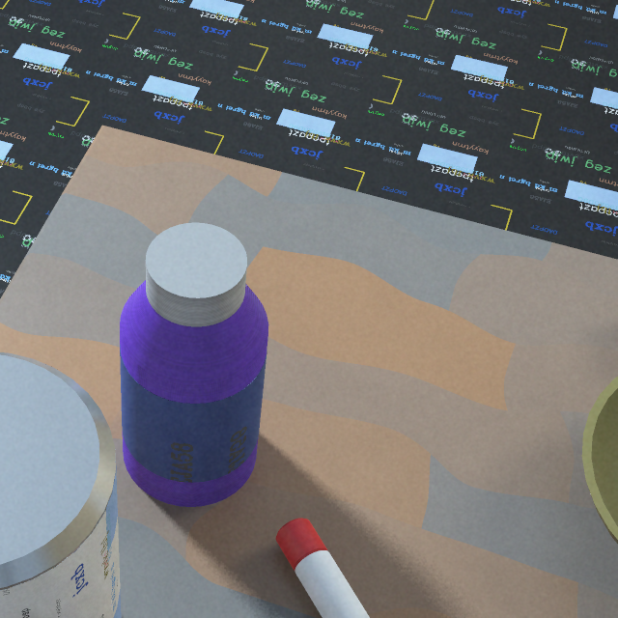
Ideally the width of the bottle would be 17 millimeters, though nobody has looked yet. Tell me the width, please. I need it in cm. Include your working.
Depth ≈ 44.6 cm
Opposite edges: (121, 365), (265, 365)
Span in the image = 265 - 121 = 144 px
Focal length ≈ 1440 px
Physical span = depth × span in the image / focal length = 44.6 × 144 / 1440 = 4.5 cm
